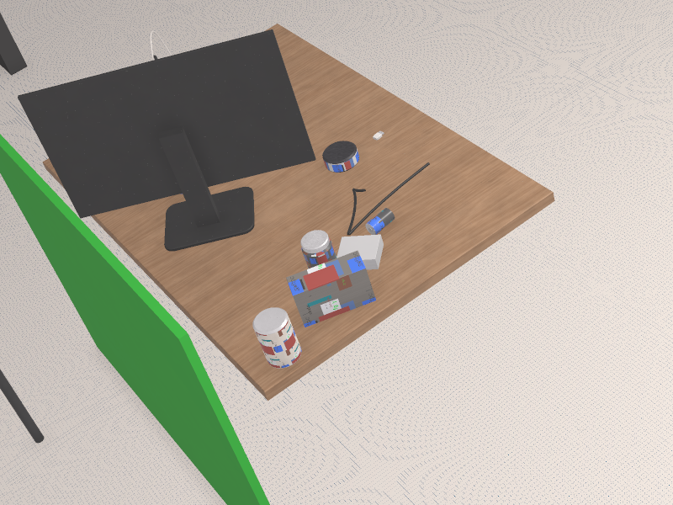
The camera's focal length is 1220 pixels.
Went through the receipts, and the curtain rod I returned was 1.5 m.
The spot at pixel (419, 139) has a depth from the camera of 2.9 m.
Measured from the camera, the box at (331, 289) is 2.5 m away.
